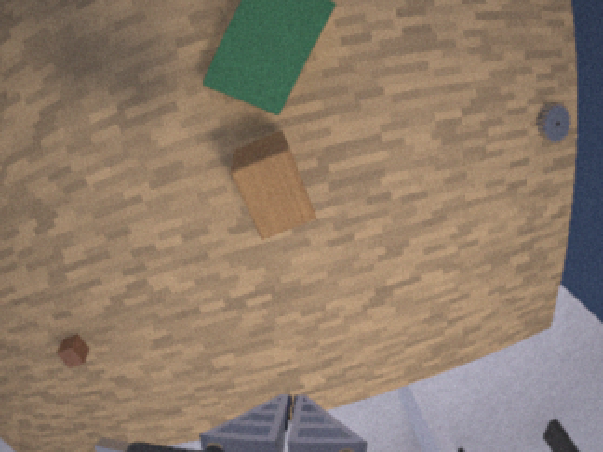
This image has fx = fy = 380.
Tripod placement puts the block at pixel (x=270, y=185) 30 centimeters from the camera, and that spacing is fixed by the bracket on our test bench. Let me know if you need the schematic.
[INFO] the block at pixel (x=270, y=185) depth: 30 centimeters
